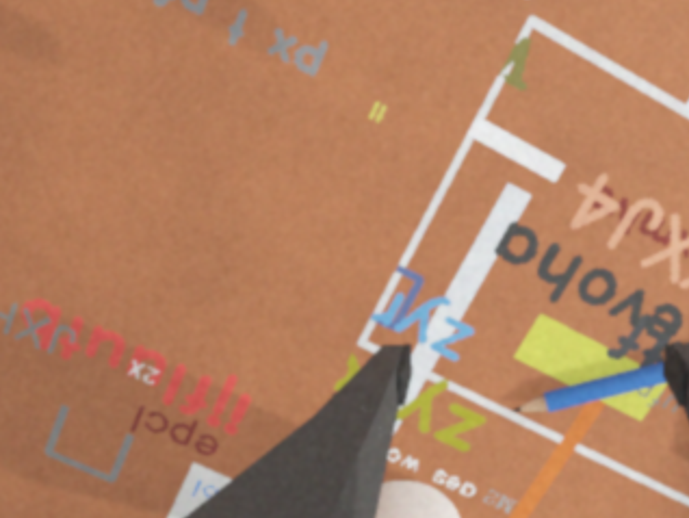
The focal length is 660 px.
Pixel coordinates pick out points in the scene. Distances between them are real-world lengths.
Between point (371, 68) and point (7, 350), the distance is 181 millimeters.
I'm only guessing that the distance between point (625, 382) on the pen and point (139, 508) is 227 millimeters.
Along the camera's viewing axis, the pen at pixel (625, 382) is 233 millimeters out.
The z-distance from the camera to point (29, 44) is 250 millimeters.
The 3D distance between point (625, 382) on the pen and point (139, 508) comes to 210 millimeters.
